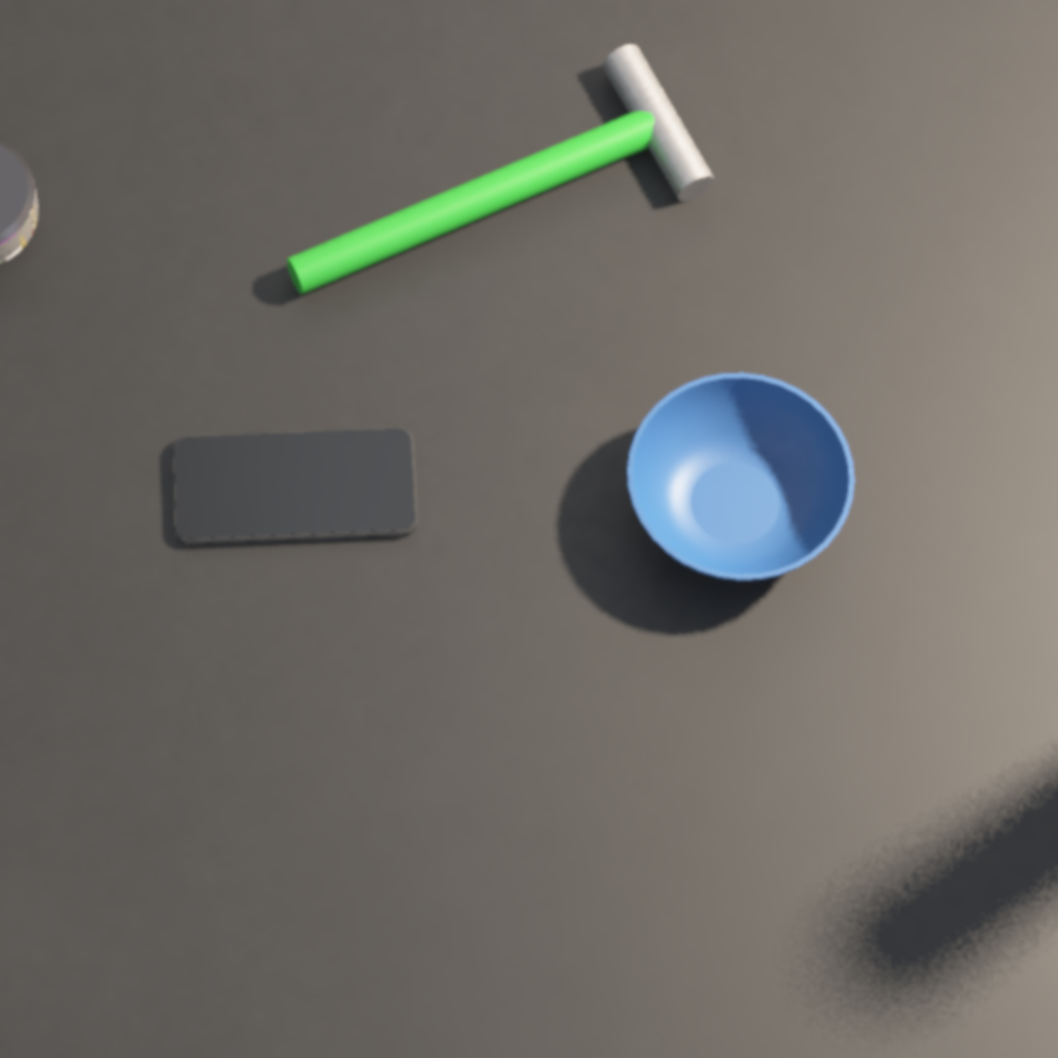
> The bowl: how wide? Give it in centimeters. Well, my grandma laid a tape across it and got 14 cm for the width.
14
